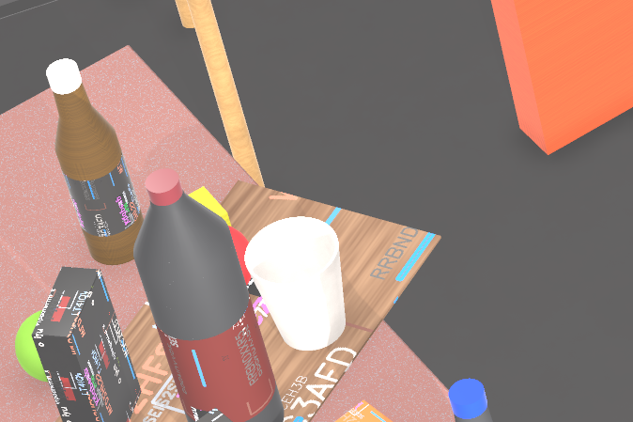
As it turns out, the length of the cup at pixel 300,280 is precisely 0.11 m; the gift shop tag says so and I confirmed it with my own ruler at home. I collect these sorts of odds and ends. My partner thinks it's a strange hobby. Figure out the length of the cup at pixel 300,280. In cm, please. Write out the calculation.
Physical size: about 11.0 cm (as stated)
No estimate is needed, so the answer is 11.0 cm.
